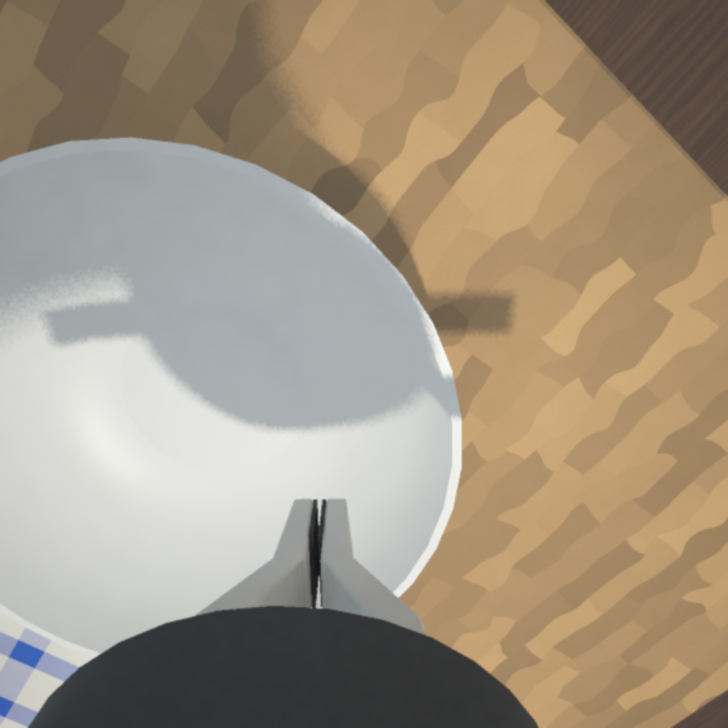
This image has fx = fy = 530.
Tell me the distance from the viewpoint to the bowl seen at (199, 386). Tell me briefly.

Close to 219 mm.

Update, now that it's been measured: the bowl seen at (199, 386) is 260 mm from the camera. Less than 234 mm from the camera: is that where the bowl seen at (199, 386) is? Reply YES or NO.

NO.

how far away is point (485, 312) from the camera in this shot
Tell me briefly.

It's 250 mm away.

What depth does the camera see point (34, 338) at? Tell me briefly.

The depth is 235 mm.

